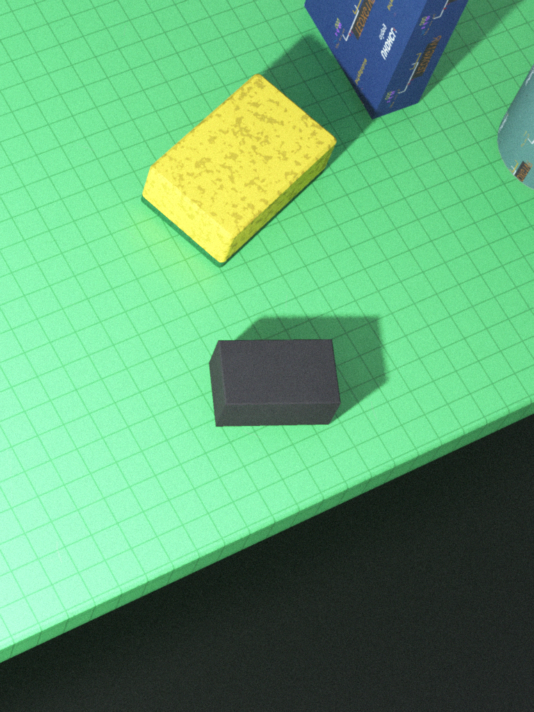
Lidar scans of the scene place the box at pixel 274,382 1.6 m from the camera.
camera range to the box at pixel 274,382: 1.6 m
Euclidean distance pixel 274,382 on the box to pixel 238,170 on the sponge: 0.2 m
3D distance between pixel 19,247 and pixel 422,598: 1.1 m
